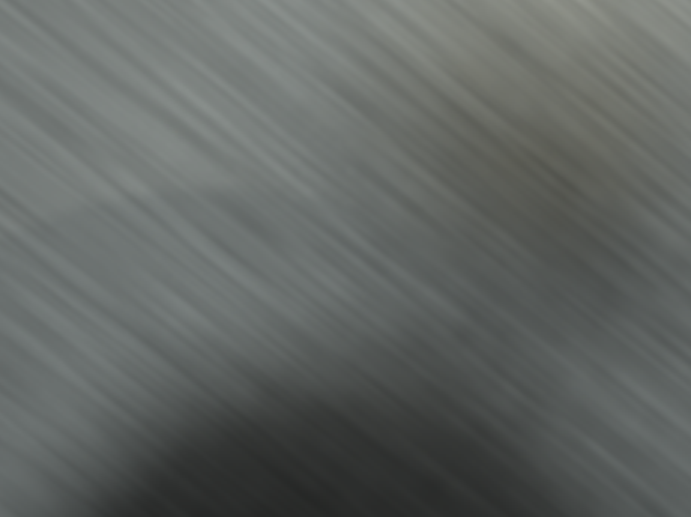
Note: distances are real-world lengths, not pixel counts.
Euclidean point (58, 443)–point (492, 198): 0.08 metres
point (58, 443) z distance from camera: 0.22 metres
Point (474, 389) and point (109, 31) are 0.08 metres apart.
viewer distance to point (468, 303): 0.19 metres
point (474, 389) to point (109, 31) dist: 0.08 metres
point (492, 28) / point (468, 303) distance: 0.04 metres
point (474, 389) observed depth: 0.19 metres
